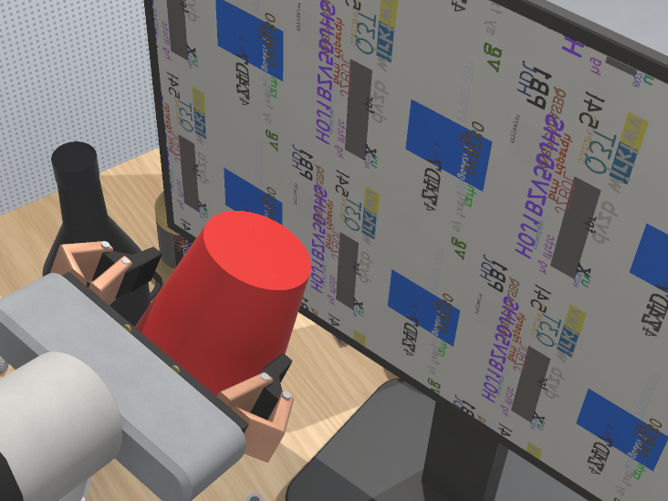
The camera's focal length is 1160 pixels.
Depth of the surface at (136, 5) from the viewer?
140.1 centimeters.
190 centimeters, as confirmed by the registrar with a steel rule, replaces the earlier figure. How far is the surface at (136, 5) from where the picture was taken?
190 centimeters.
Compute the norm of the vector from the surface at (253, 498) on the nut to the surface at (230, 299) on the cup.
50.1 centimeters.
